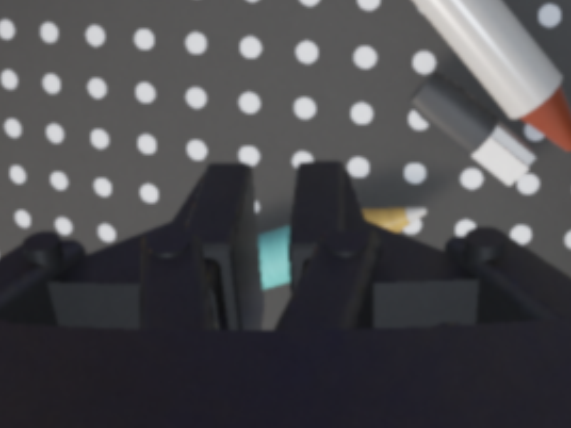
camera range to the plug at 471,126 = 0.21 m
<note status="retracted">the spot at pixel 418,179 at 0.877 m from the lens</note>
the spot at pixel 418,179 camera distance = 0.234 m
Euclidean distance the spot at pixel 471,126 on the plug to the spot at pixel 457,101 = 0.008 m
